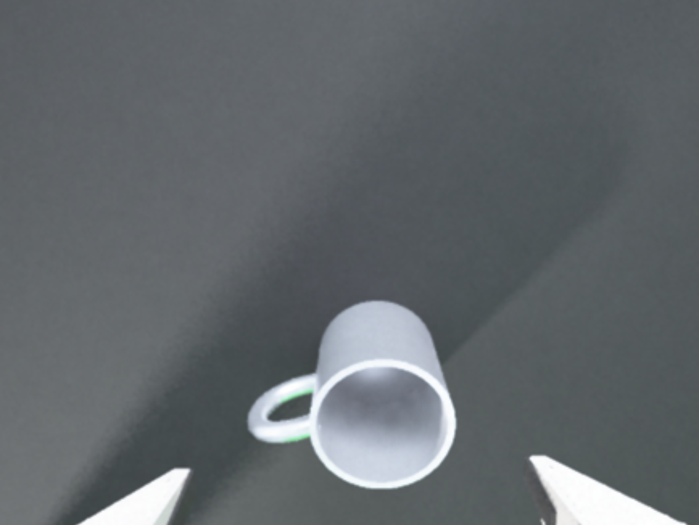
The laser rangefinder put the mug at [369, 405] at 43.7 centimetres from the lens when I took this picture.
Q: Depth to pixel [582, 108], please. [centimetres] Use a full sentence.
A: Seen from the camera, pixel [582, 108] lies at a depth of 38.1 centimetres.
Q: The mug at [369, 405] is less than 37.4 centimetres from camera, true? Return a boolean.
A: False
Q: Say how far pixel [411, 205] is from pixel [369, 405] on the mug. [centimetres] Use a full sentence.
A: A straight line from pixel [369, 405] on the mug to pixel [411, 205] would be 15.7 centimetres long.
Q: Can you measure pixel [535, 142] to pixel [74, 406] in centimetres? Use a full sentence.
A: Measured in 3D, the distance from pixel [535, 142] to pixel [74, 406] is 39.8 centimetres.
